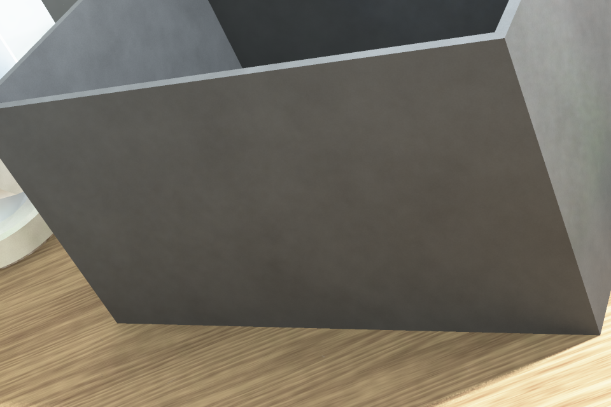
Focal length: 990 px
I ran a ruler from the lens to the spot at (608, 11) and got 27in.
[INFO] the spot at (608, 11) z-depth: 27in.
